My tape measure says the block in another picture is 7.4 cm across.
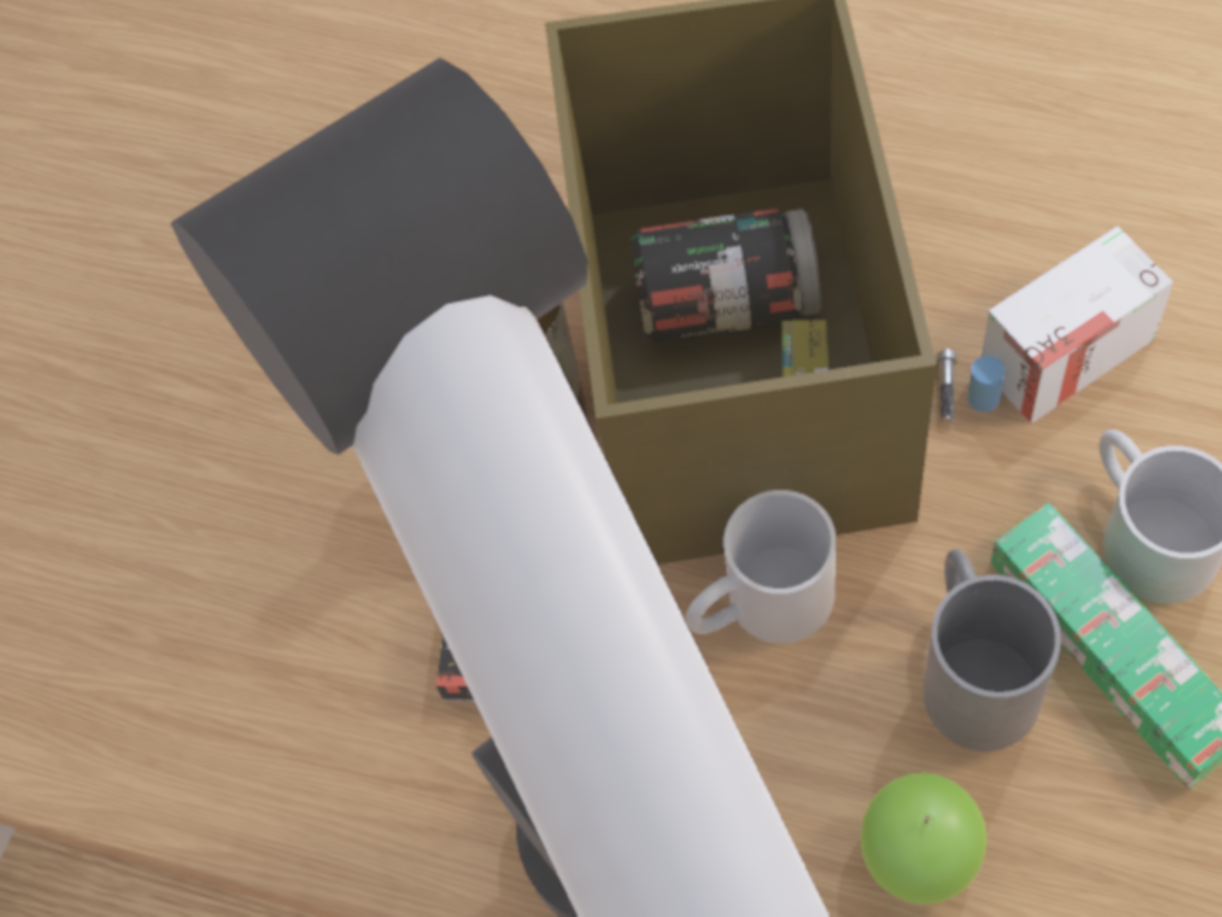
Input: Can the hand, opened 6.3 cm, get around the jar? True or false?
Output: False.
